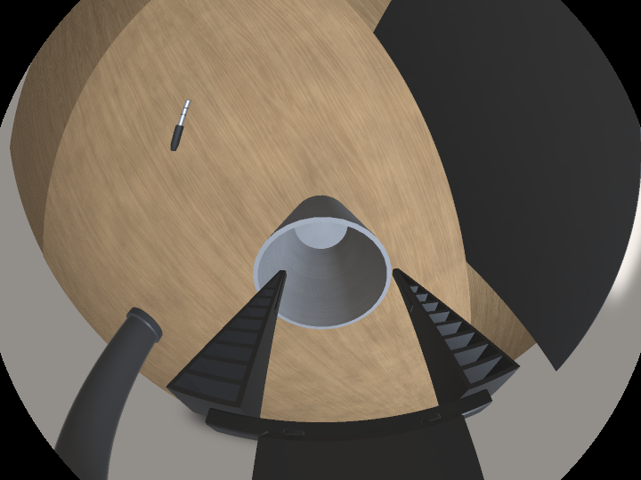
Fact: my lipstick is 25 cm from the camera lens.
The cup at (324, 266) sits 20.9 cm from the camera.
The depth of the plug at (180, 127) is 16.6 cm.
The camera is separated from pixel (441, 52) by 36.3 cm.
